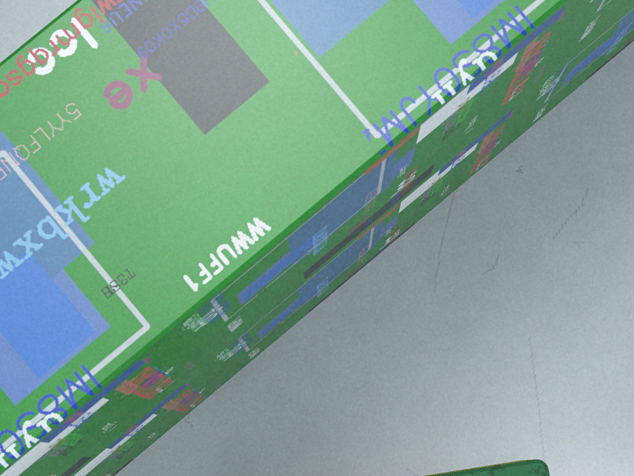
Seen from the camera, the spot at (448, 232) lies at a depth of 54.1 centimeters.
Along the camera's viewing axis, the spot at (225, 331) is 41.7 centimeters out.
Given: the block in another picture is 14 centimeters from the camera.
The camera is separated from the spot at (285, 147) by 34.8 centimeters.
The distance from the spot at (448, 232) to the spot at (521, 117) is 5.6 centimeters.
